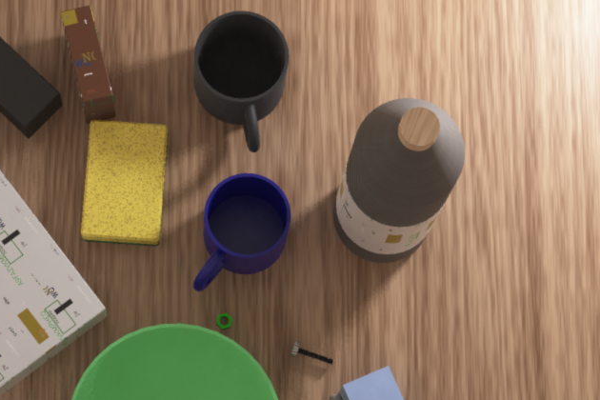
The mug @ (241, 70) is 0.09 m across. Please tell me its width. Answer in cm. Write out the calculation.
Real size ≈ 9.0 cm (as stated)
Answer: 9.0 cm
